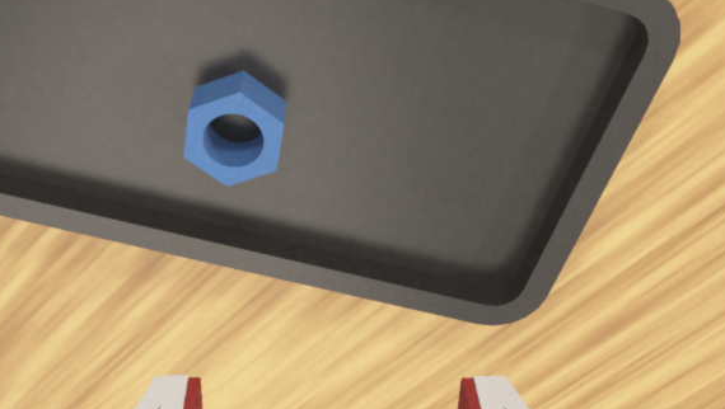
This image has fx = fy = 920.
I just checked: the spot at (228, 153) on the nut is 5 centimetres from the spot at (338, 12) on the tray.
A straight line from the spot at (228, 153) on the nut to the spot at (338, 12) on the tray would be 5 centimetres long.
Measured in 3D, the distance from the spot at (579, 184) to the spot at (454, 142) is 4 centimetres.
